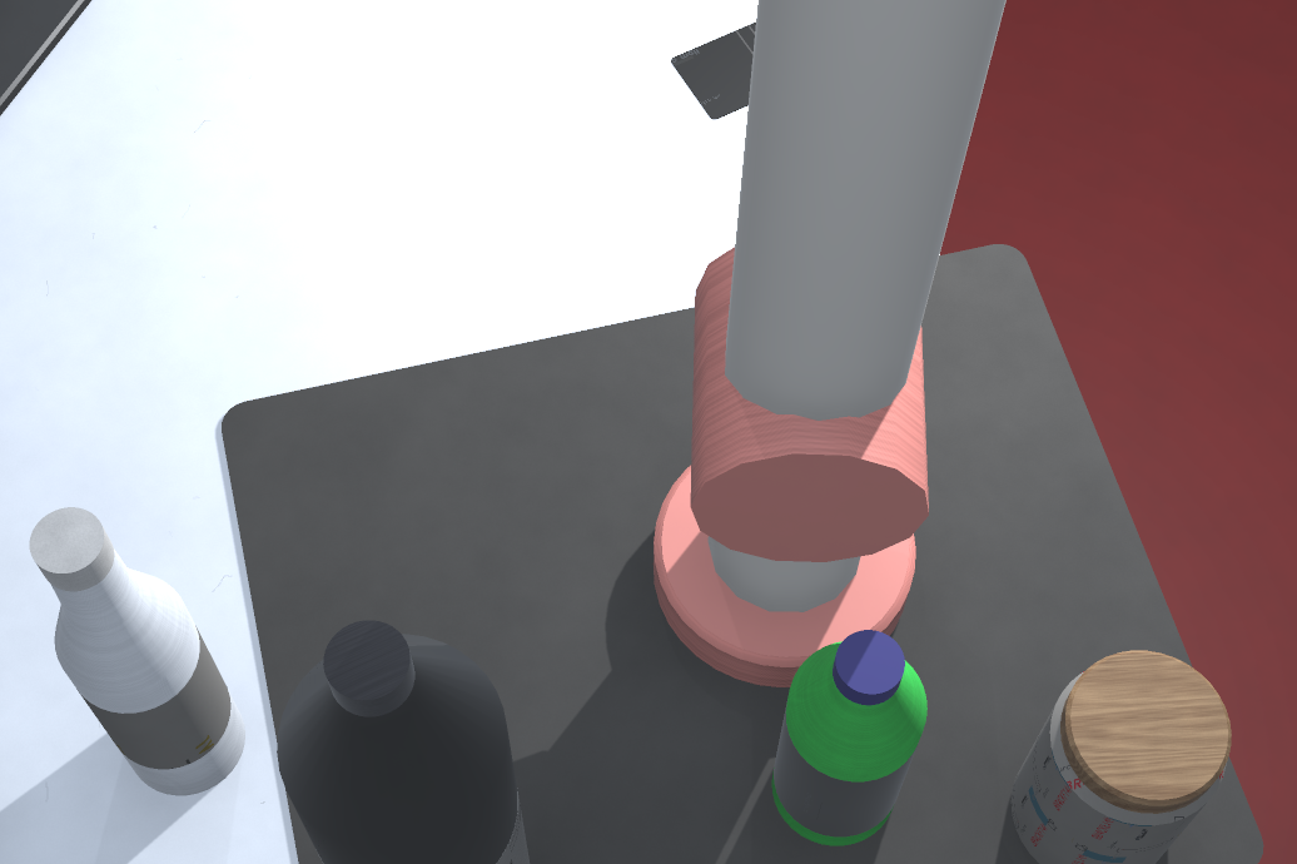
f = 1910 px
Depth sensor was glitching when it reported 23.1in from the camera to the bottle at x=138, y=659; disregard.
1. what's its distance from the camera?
~32.7in
